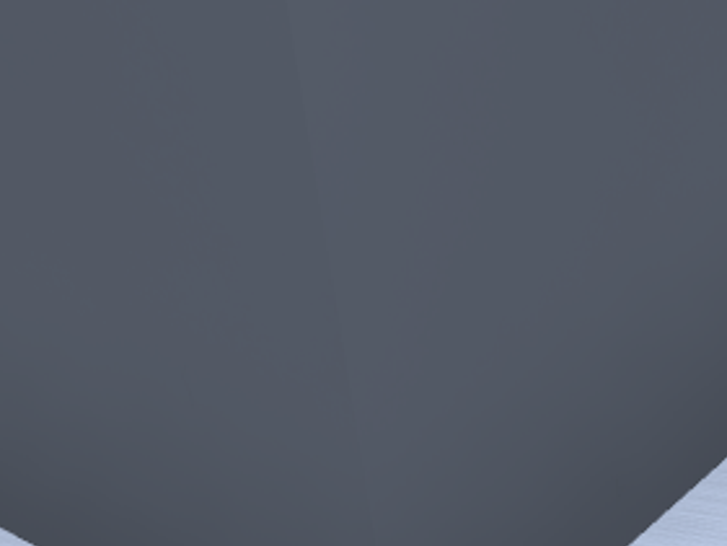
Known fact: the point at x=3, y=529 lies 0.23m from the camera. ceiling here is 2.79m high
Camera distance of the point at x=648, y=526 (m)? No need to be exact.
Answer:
~0.21m
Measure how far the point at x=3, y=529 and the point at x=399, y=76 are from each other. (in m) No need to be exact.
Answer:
~0.09m
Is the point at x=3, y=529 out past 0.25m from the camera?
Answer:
no
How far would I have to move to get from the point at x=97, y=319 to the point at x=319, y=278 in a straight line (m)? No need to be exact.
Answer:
~0.04m
